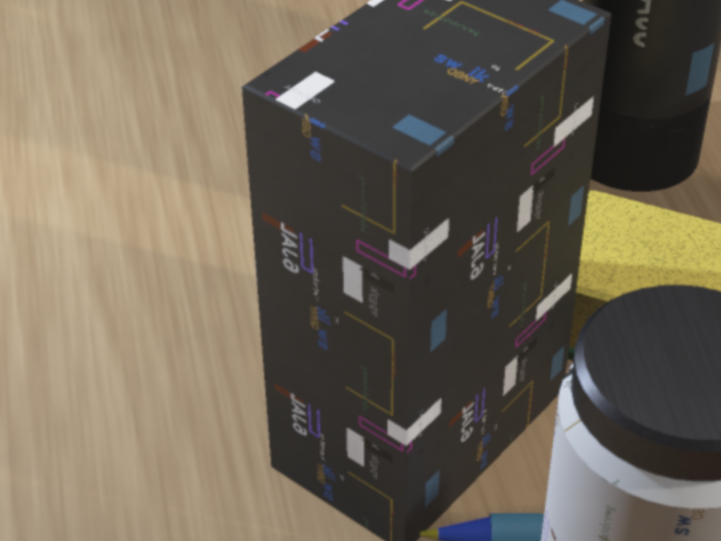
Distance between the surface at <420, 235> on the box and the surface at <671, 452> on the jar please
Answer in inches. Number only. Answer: 3.9
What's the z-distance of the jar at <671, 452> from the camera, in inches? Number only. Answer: 13.6
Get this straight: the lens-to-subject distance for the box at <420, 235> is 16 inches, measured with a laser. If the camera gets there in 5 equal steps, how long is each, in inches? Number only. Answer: 3.2
